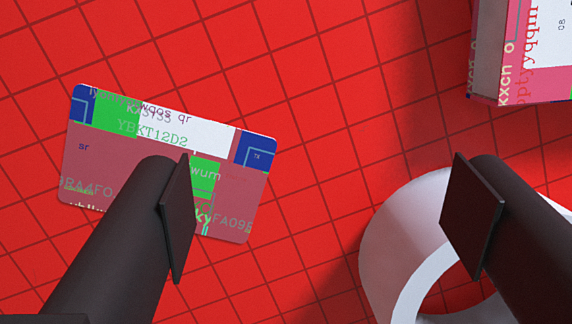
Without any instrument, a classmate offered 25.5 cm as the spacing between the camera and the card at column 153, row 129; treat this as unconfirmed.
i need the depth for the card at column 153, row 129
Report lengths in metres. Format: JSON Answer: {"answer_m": 0.164}
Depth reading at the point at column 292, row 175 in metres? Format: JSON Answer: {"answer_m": 0.176}
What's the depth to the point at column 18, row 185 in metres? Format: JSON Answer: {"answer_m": 0.168}
